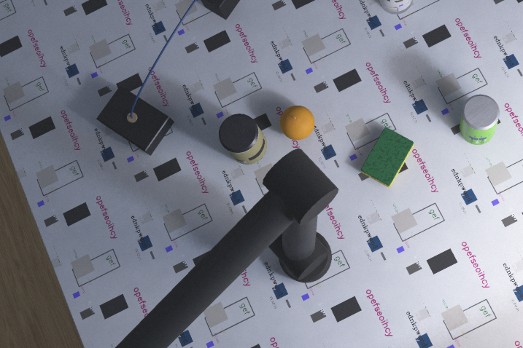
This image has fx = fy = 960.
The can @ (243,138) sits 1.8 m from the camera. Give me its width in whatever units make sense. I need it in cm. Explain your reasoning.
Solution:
Depth: about 180.0 cm (given)
Opposite edges: (227, 149), (259, 128)
Size in the image = sqrt((259 - 227)^2 + (149 - 128)^2) = 38 px
True size = depth * size in the image / focal length = 180.0 * 38 / 960 = 7.1 cm
